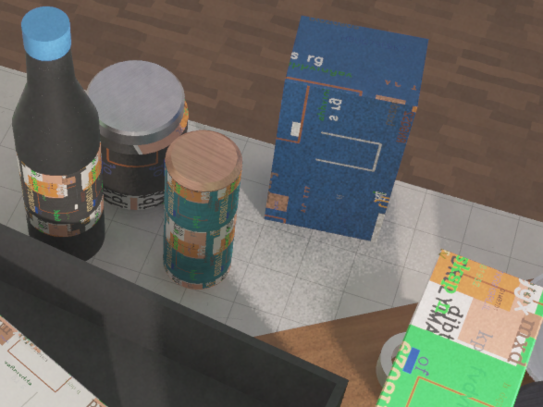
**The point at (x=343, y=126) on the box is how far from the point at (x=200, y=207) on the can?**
about 11.7cm

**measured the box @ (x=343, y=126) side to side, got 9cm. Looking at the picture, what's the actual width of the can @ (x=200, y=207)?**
about 5.1cm

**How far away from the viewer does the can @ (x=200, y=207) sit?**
about 79.4cm

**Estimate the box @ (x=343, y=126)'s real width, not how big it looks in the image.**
9cm

